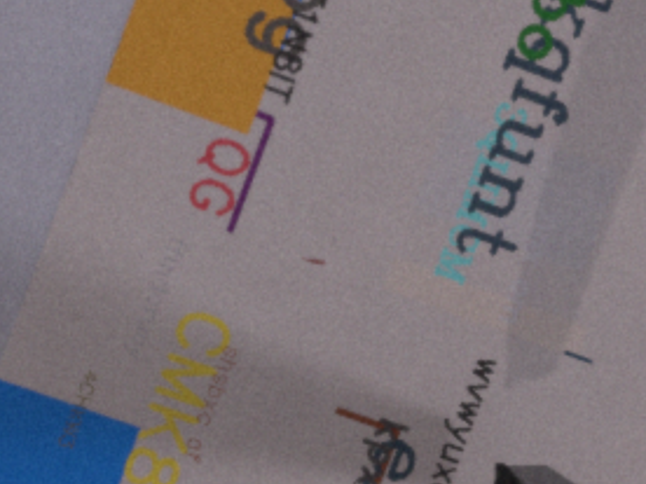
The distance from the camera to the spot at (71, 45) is 14 centimetres.
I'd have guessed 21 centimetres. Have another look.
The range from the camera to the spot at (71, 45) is 14 centimetres.
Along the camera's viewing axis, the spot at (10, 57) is 13 centimetres out.
